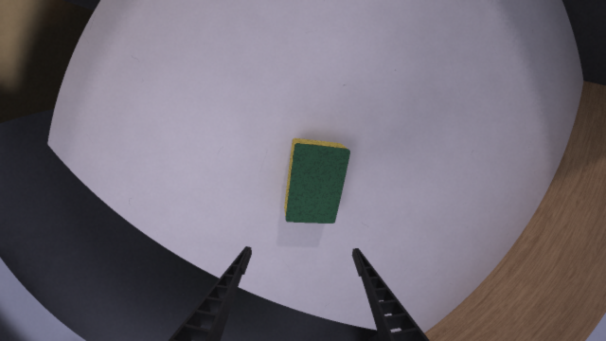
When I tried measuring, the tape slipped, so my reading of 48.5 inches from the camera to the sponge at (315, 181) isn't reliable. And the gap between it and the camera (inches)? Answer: Seen from the camera, the sponge at (315, 181) lies at a depth of 9.2 inches.
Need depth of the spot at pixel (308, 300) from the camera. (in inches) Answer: The distance between the lens and the spot at pixel (308, 300) is 13.8 inches.
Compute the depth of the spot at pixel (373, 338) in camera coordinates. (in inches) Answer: The spot at pixel (373, 338) has a depth from the camera of 63.7 inches.
